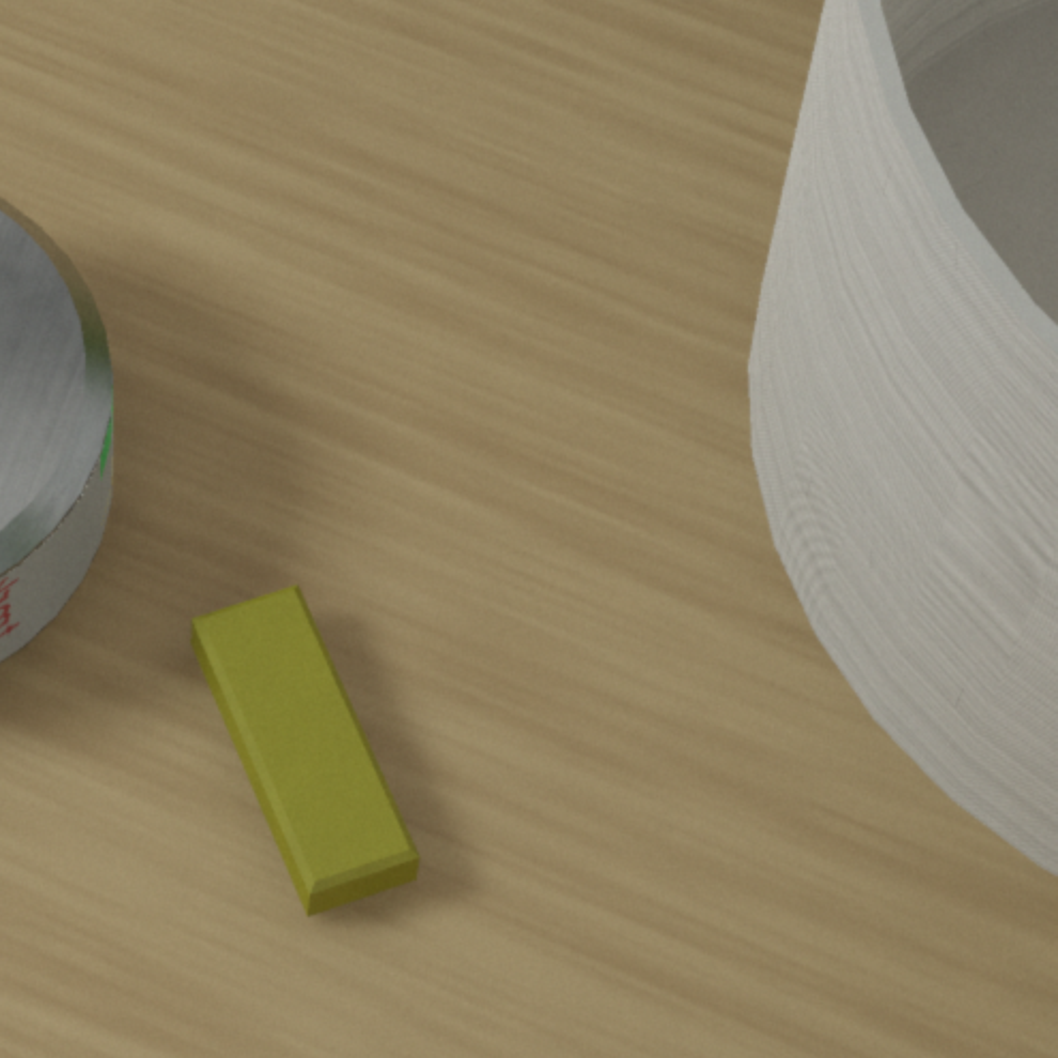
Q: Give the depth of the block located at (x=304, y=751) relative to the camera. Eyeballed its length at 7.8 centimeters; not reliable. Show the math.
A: True size ≈ 5.0 cm
Endpoints: (242, 604), (367, 895)
Size in pixels = √((367 − 242)² + (895 − 604)²) = 317 px
Focal length ≈ 3660 px
Depth = focal length × true size / size in pixels = 3660 × 5.0 / 317 = 57.7 cm
